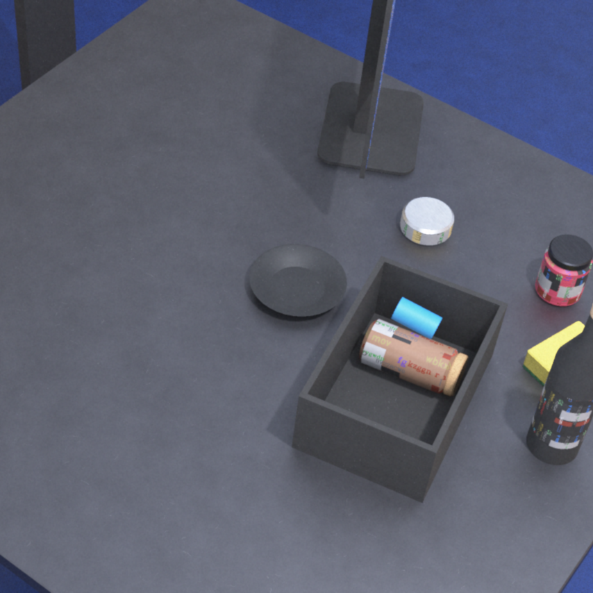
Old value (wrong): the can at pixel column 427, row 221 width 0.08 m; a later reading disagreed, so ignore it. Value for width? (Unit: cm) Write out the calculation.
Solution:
Distance ≈ 219.0 cm
Endpoints: (401, 216), (452, 226)
Apparent size = √((452 - 401)² + (226 - 216)²) = 52 px
Focal length ≈ 1350 px
Physical size = distance × apparent size / focal length = 219.0 × 52 / 1350 = 8.4 cm
